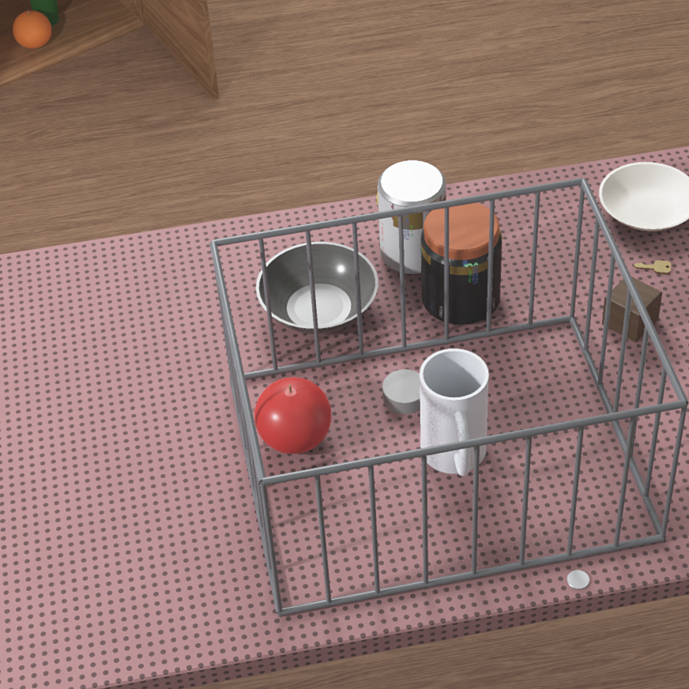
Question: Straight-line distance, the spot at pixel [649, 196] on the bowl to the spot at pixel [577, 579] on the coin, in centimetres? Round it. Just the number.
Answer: 54

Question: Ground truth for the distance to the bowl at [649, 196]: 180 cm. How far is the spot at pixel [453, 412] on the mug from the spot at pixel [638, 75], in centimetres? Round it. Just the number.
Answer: 176

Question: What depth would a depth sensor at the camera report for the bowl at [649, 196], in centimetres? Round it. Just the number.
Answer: 180

